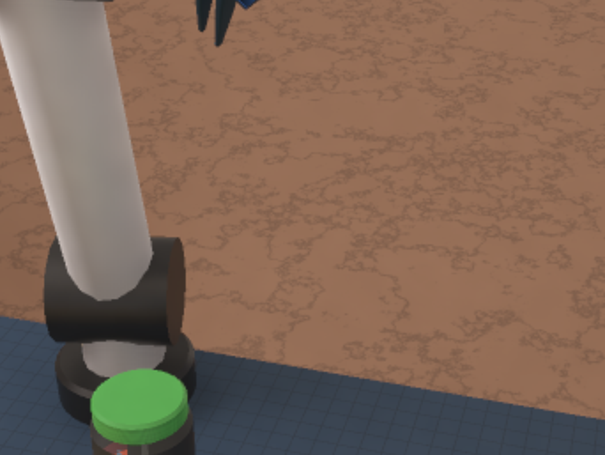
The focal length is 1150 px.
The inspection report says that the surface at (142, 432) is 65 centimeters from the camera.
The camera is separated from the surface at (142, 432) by 65 centimeters.
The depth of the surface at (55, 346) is 95.9 centimeters.
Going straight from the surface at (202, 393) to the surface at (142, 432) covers 25.3 centimeters.
